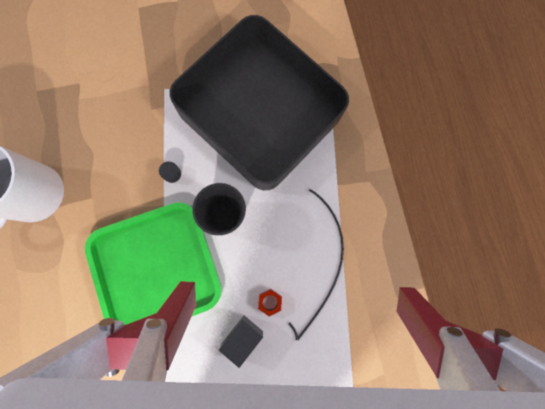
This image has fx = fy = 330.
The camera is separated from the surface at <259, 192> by 50.5cm.
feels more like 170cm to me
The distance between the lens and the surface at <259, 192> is 50.5cm.
